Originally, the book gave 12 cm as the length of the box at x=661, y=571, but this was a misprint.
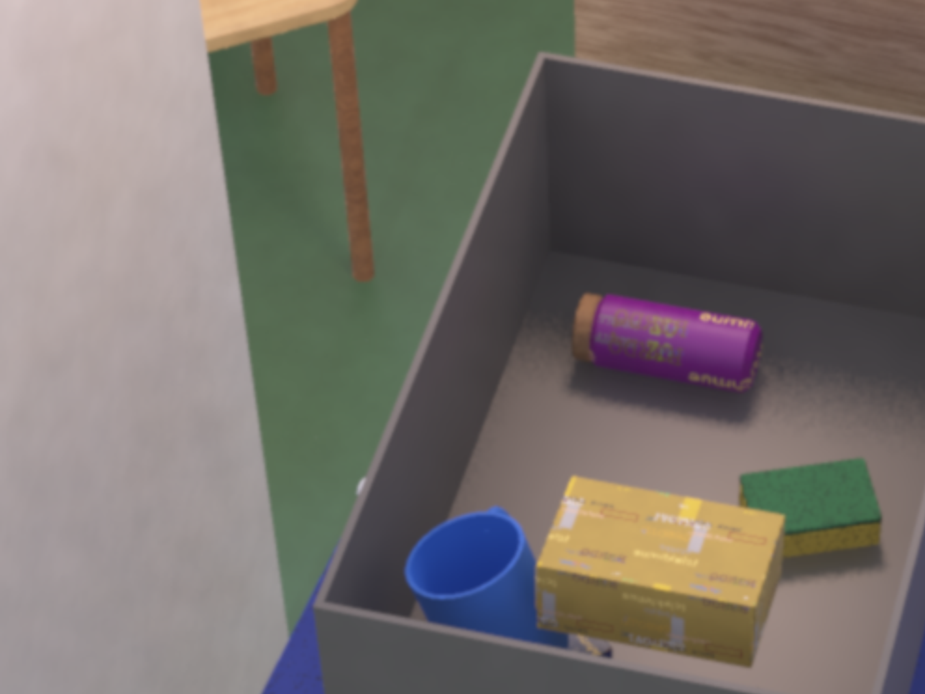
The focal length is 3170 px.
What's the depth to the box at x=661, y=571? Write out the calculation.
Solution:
Physical size ≈ 16.8 cm
Edges: (544, 549), (775, 593)
Apparent size = √((775 - 544)² + (593 - 549)²) = 235 px
Distance = focal length × physical size / apparent size = 3170 × 16.8 / 235 = 226.6 cm
